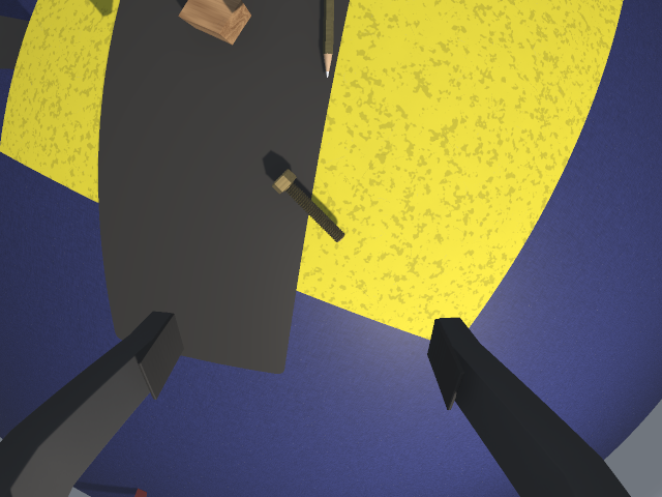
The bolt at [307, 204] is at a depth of 27.7 centimeters.
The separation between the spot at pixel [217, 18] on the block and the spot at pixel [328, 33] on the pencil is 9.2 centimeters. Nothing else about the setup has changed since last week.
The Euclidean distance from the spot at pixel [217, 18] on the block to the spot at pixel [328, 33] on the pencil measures 9.2 centimeters.
